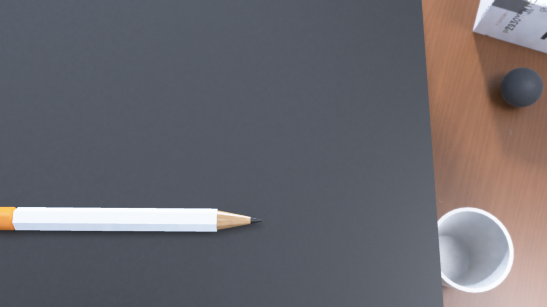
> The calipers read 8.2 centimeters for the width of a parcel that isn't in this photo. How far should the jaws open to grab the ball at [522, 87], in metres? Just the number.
0.039
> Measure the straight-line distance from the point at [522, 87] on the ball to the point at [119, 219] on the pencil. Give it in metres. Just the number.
0.509
